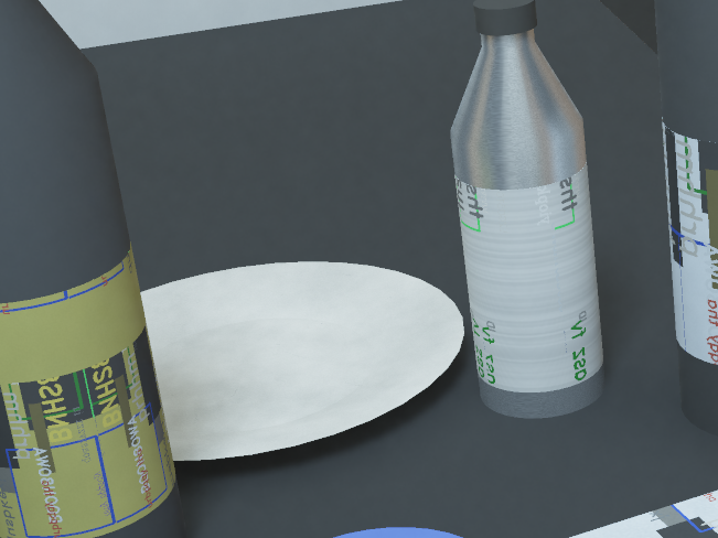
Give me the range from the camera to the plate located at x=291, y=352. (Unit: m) 1.04 metres.
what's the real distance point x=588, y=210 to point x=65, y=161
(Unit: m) 0.284 metres.
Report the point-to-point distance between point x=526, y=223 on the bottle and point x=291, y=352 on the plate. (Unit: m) 0.2 metres.
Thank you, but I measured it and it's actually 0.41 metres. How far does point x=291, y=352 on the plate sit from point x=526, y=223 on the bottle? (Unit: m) 0.41 metres.
